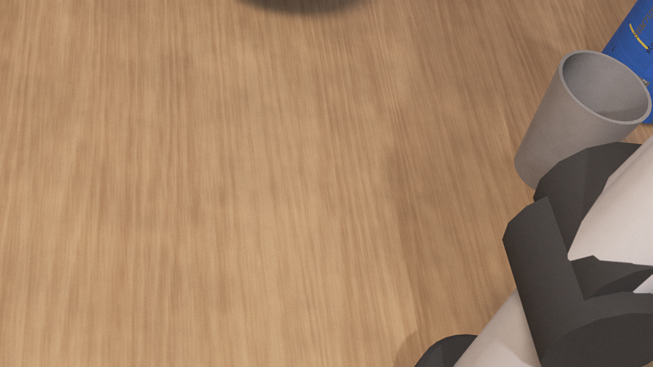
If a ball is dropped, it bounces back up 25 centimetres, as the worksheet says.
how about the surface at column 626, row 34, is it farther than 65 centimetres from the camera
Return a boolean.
True

